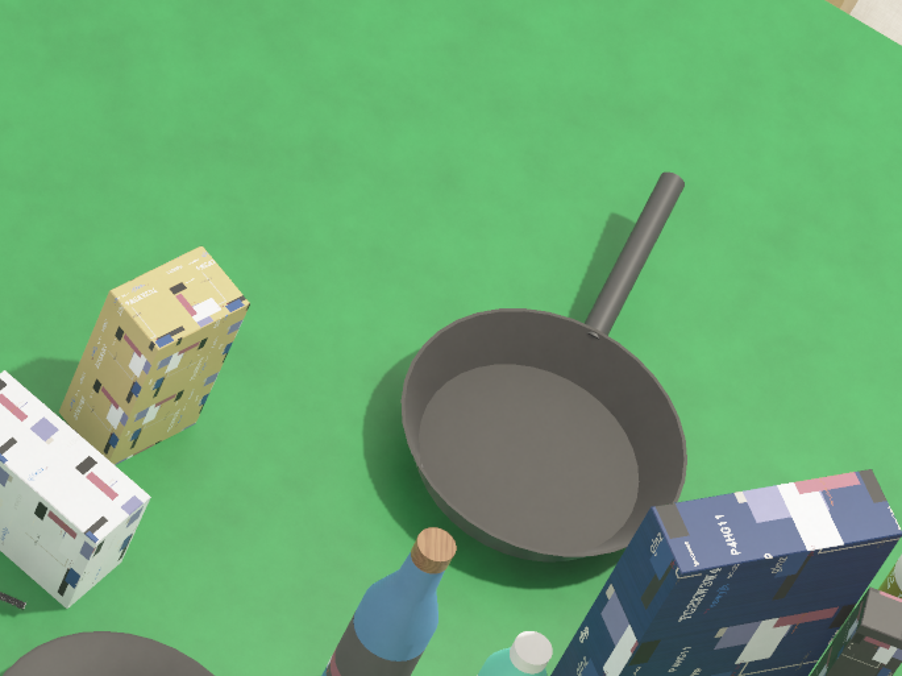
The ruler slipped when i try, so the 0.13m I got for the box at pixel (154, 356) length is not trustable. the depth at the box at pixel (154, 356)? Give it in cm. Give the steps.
True span ≈ 18.6 cm
Endpoints: (106, 458), (202, 248)
Apparent span = √((202 − 106)² + (458 − 248)²) = 231 px
Focal length ≈ 5280 px
Depth = focal length × true span / apparent span = 5280 × 18.6 / 231 = 425.1 cm
